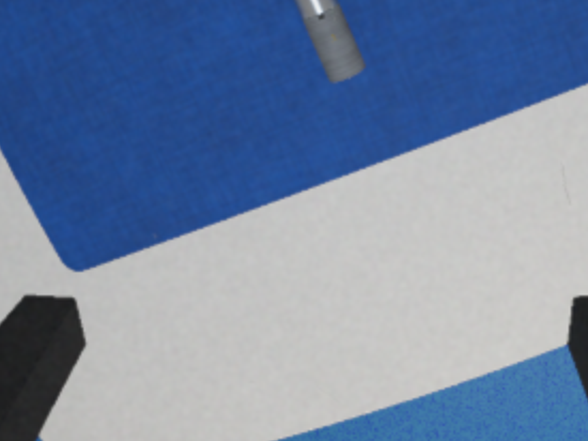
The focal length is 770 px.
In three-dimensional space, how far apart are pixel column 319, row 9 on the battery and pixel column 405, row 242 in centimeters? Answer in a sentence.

Measured in 3D, the distance from pixel column 319, row 9 on the battery to pixel column 405, row 242 is 13.1 cm.

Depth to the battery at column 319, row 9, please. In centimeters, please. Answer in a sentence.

The depth at the battery at column 319, row 9 is 32.6 cm.

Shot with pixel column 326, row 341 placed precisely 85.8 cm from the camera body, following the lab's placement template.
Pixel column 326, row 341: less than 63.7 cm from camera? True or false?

False.

